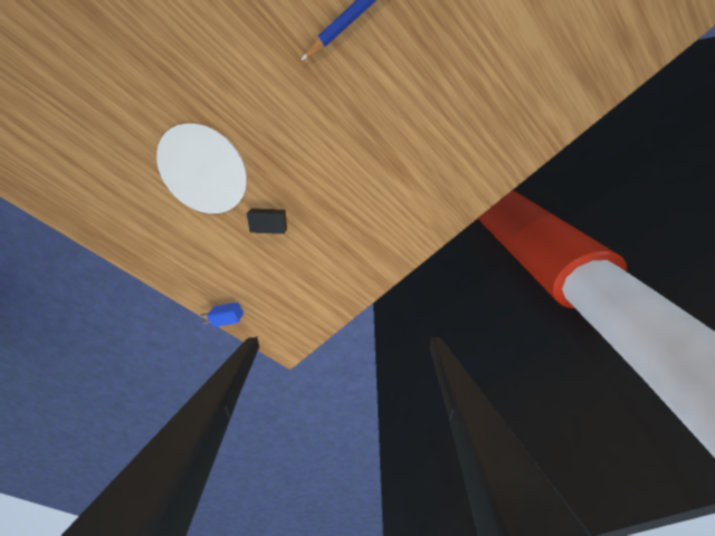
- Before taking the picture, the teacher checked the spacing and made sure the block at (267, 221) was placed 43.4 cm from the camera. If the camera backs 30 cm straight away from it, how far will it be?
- 73.4 cm
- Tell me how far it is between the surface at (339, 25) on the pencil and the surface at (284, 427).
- approx. 291 cm
